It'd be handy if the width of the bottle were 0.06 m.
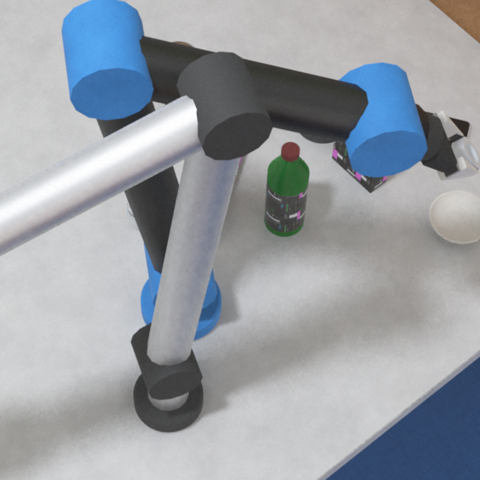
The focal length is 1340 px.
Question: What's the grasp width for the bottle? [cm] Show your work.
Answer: Depth ≈ 220.2 cm
Endpoints: (266, 187), (307, 191)
Apparent size = √((307 − 266)² + (191 − 187)²) = 41 px
Physical size = depth × apparent size ÷ focal length = 220.2 × 41 ÷ 1340 = 6.7 cm
